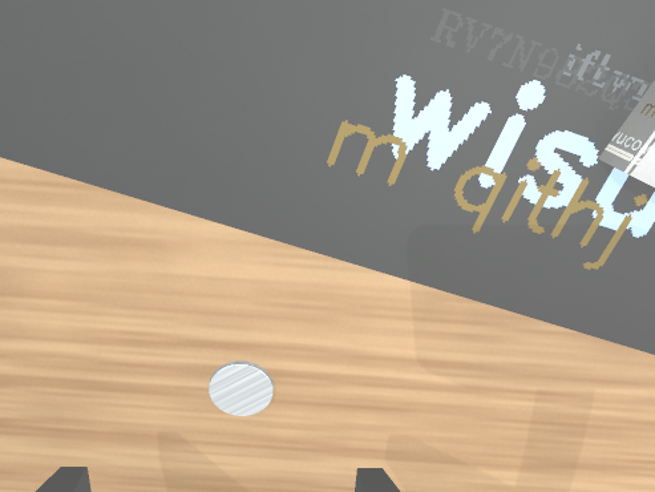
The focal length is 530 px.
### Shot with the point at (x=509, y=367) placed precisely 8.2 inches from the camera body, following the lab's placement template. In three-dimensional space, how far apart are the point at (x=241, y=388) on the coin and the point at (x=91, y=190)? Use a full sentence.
Between the point at (x=241, y=388) on the coin and the point at (x=91, y=190), the distance is 3.6 inches.

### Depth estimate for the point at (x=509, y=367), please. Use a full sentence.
The point at (x=509, y=367) is at a depth of 8.2 inches.

